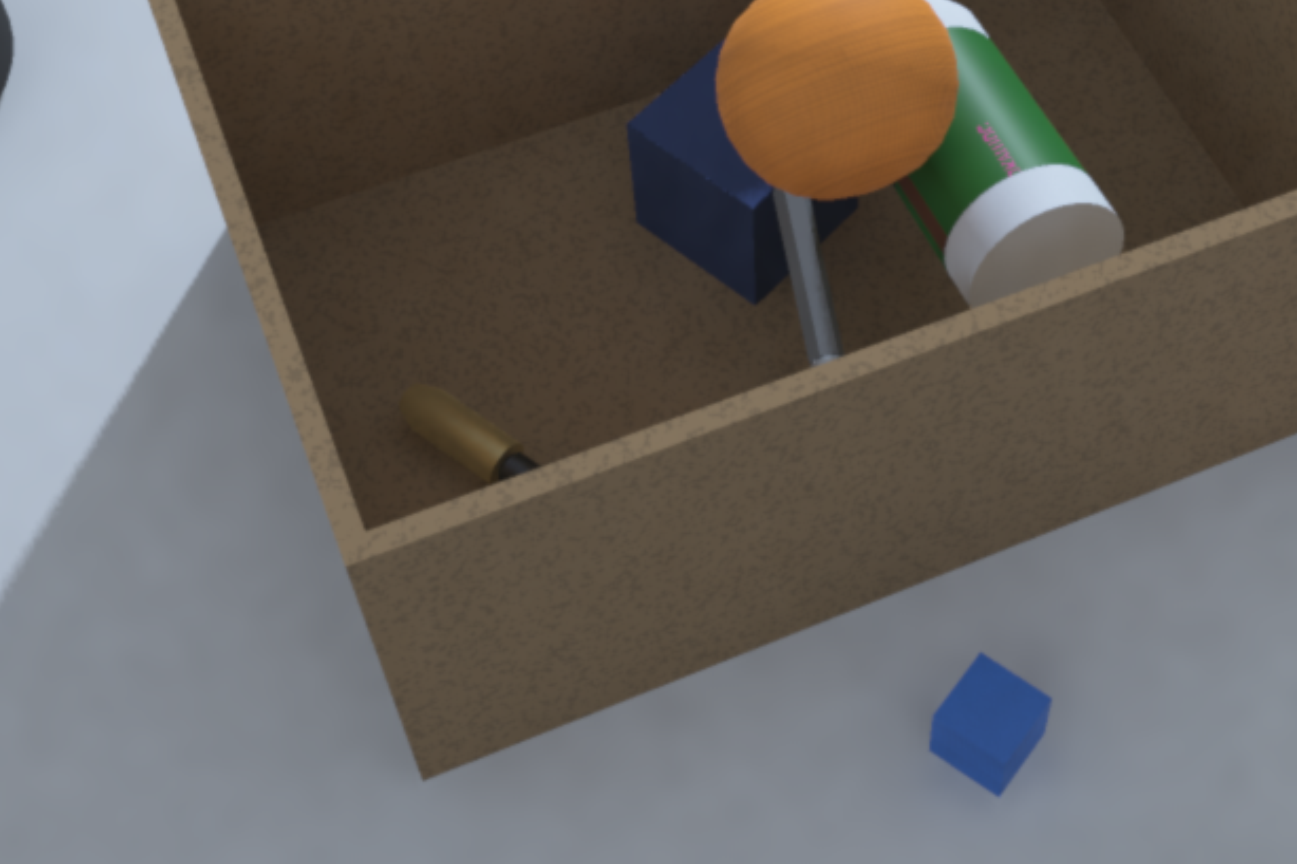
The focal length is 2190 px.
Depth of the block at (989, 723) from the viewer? 562 mm
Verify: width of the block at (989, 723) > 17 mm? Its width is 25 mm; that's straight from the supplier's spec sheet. yes
